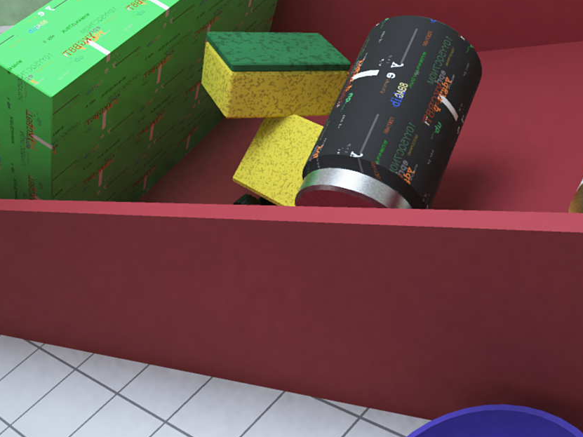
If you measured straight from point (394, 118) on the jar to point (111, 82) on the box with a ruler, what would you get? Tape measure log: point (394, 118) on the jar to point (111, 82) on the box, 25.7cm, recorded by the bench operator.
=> 25.7cm
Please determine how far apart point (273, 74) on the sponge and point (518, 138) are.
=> Approx. 21.4cm
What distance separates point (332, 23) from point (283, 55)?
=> Approx. 29.7cm
